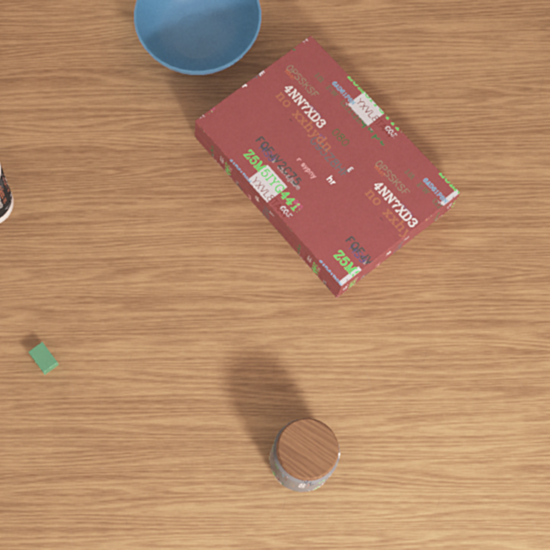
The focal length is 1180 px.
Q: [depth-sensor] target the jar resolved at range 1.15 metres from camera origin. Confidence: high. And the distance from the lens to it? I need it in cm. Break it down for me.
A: Distance ≈ 115.0 cm (your figure)
So the depth is 115.0 cm.
